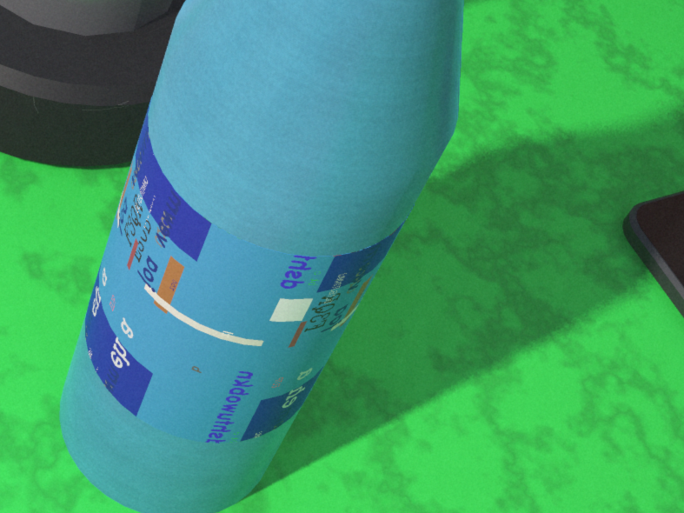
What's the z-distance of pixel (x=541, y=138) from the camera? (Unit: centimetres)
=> 50.2
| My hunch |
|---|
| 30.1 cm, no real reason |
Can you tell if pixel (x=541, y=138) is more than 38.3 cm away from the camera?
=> yes
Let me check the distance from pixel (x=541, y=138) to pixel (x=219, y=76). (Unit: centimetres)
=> 26
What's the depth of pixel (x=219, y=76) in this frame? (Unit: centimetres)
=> 25.9
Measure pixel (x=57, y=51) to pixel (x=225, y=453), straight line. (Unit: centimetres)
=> 13.6
